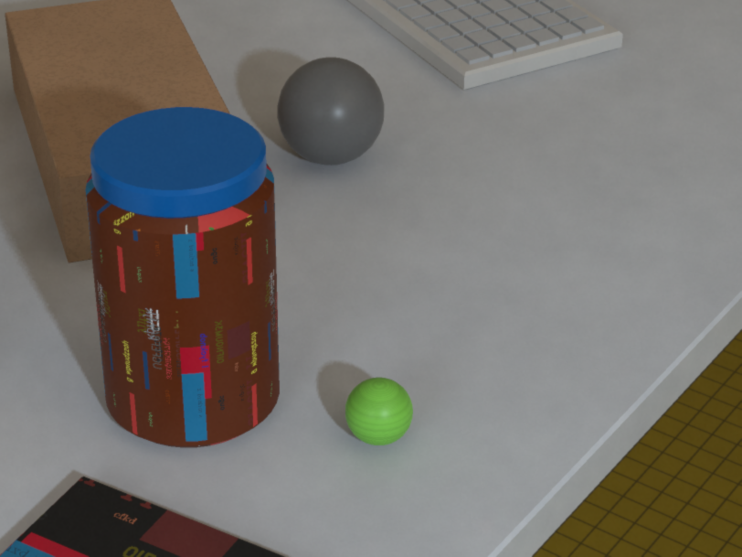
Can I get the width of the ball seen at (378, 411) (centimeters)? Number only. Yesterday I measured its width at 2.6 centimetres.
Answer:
2.6
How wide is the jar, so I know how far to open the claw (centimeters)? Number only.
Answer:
7
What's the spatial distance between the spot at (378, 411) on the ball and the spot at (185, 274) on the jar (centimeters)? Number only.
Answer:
9.6
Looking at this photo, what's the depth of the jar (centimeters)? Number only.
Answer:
64.4
